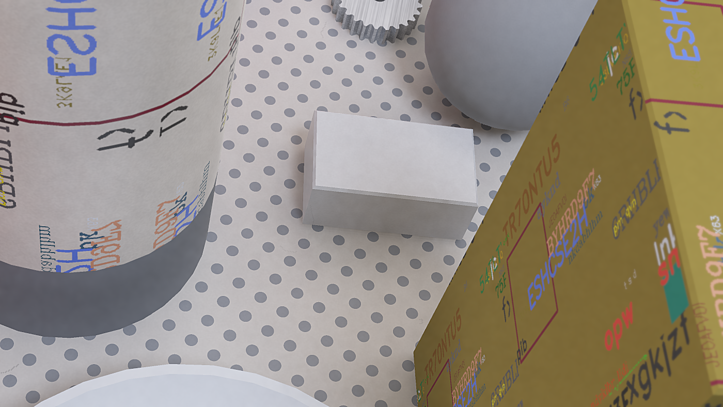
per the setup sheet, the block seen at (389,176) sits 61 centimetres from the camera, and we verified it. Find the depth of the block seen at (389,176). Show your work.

Depth = 61.0 cm (your figure)
Answer: 61.0 cm
